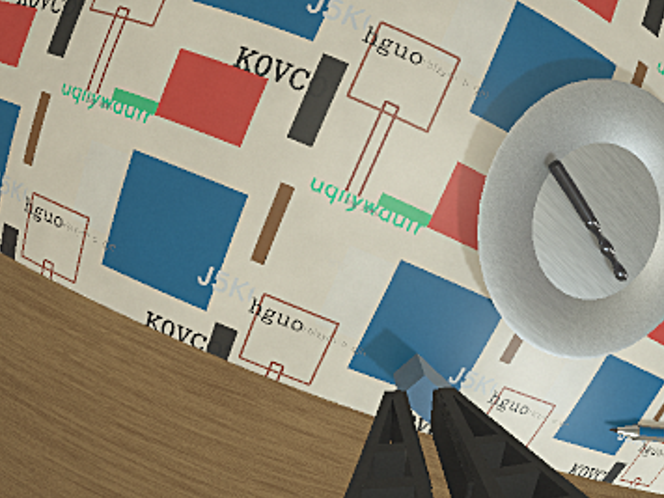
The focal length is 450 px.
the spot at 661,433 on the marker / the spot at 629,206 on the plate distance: 216 mm
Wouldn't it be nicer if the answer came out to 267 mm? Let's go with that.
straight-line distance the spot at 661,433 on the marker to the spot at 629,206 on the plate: 216 mm
